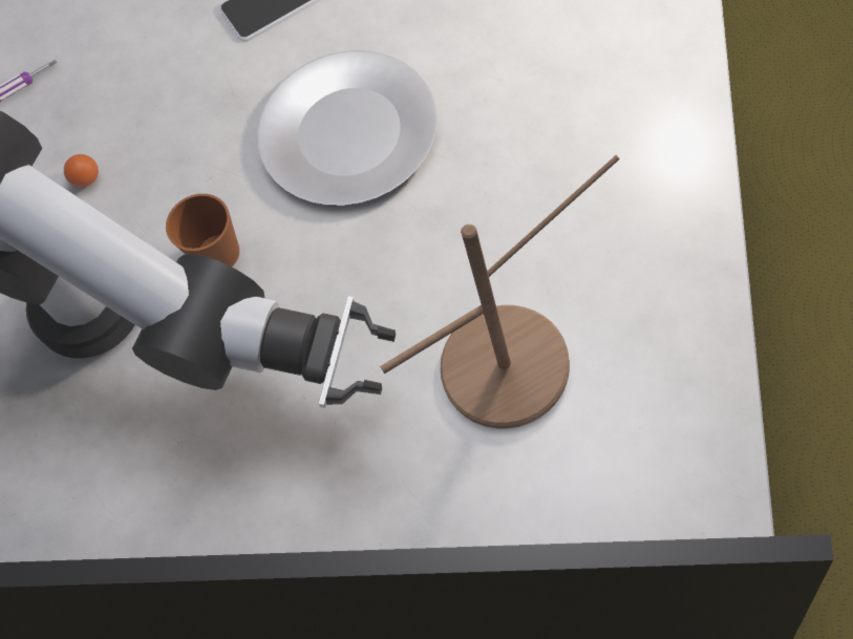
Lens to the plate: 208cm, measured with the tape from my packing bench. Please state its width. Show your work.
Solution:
Distance = 208.0 cm (as stated)
Opposite edges: (258, 127), (435, 127)
Size in the image = 435 - 258 = 177 px
Focal length: about 1310 px
Actual size = distance * size in the image / focal length = 208.0 * 177 / 1310 = 28.1 cm
